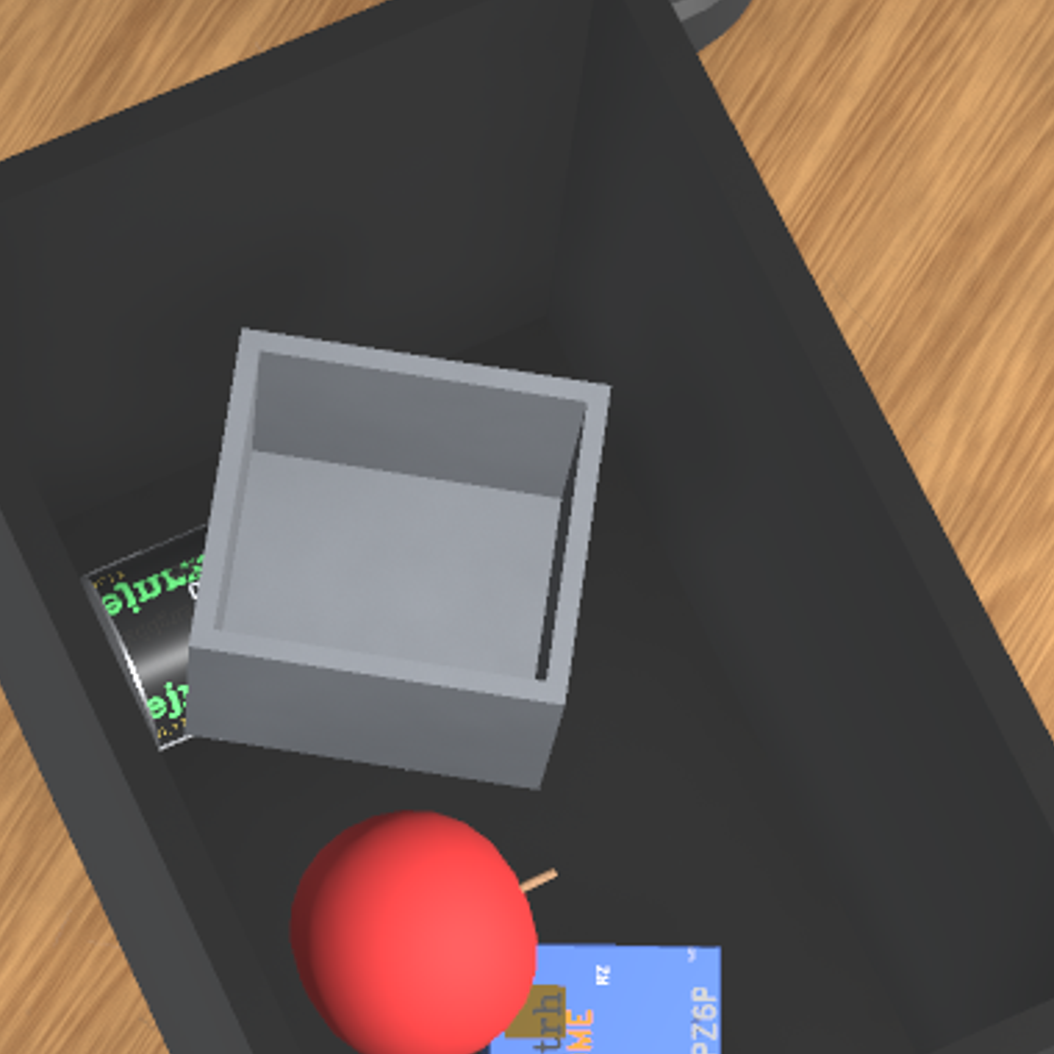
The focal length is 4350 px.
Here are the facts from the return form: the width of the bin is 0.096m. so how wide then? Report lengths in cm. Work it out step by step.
Real size = 9.6 cm (your figure)
Answer: 9.6 cm
